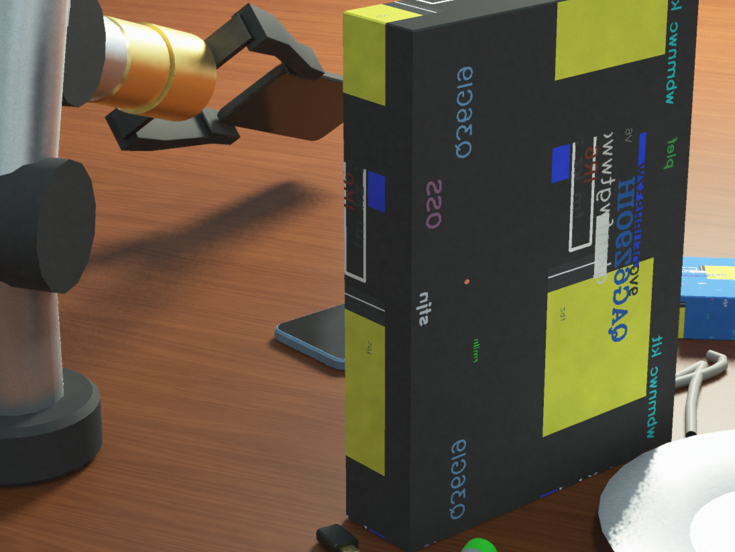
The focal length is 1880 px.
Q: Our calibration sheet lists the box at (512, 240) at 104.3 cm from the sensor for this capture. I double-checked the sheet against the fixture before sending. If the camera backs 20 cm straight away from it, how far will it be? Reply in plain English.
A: Going by the figure you gave, it's 124.3 cm.
